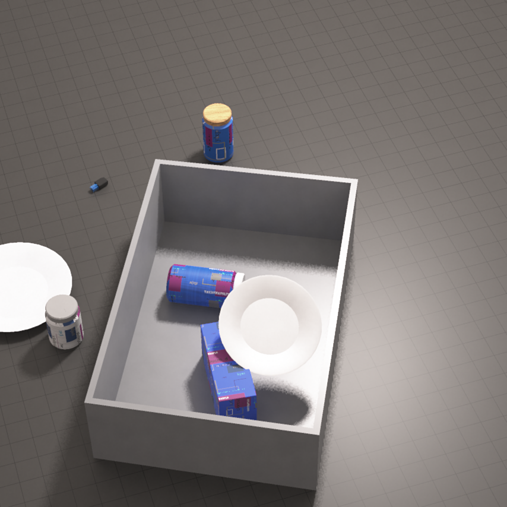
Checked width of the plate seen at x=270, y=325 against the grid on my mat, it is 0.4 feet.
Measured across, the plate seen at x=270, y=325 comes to 0.4 feet.
